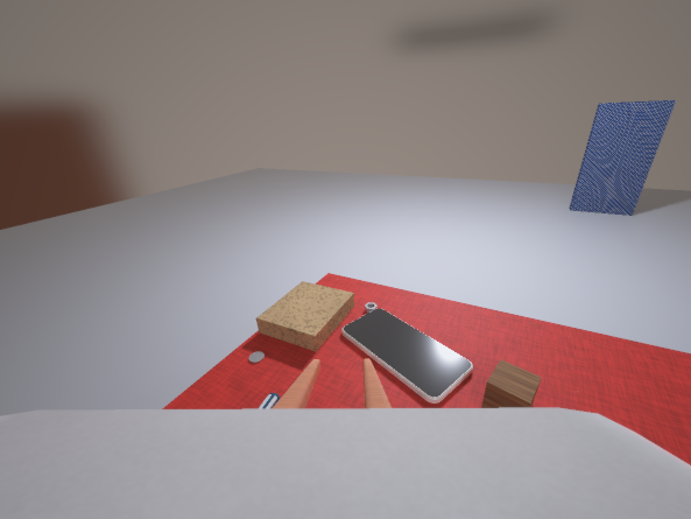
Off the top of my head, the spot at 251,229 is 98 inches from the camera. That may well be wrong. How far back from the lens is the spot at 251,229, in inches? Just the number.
112.2
